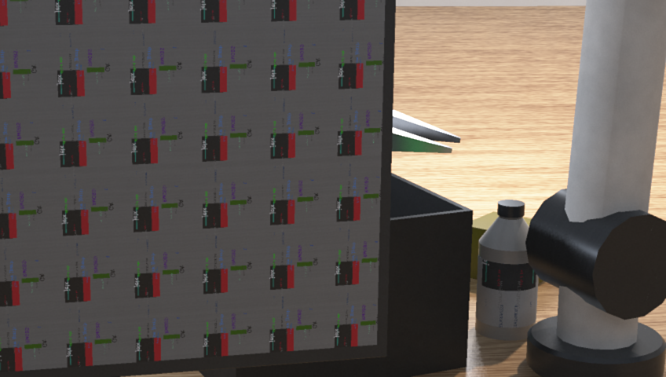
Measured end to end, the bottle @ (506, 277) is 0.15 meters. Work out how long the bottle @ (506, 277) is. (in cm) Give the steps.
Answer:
Physical span ≈ 15.0 cm (given)
There's nothing to calculate: the length is 15.0 cm.
